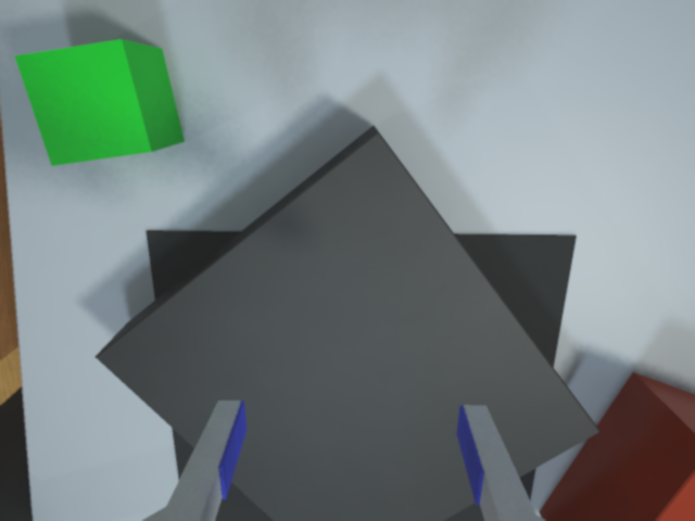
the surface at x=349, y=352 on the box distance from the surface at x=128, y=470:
19 cm.
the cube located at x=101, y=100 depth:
20 cm.
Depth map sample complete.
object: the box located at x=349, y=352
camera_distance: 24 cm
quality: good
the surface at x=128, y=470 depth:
32 cm.
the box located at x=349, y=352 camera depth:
24 cm.
